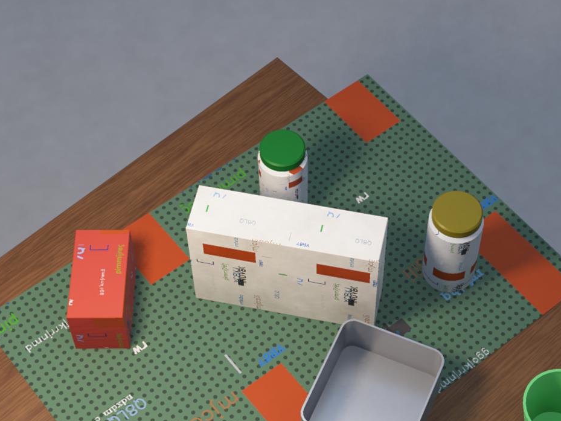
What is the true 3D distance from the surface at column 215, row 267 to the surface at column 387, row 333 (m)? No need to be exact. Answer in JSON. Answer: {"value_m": 0.2}
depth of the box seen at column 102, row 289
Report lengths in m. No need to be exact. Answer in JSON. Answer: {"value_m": 1.6}
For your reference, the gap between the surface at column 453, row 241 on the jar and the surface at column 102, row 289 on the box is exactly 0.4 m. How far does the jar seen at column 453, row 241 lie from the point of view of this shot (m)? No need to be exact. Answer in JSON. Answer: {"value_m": 1.5}
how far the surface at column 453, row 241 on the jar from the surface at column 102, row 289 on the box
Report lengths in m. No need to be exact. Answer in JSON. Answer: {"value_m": 0.4}
